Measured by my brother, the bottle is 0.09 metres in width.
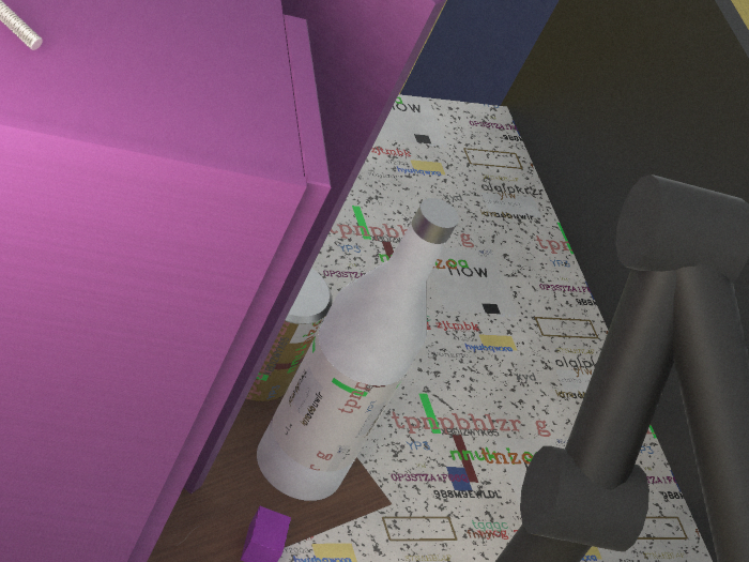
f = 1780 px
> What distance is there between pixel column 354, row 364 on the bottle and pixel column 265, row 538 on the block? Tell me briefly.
0.19 metres
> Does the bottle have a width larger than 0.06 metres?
Yes.
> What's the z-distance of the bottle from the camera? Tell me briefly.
The camera is 1.63 metres from the bottle.
